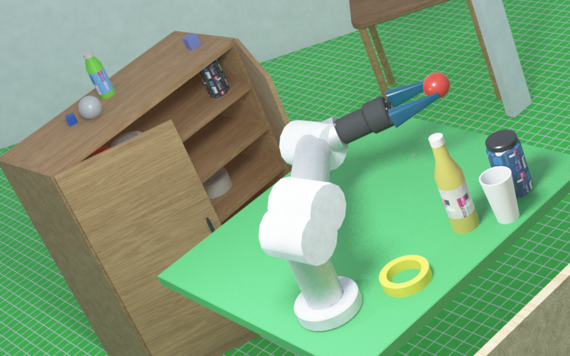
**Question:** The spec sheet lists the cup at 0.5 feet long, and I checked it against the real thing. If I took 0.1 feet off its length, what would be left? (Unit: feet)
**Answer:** 0.4 feet

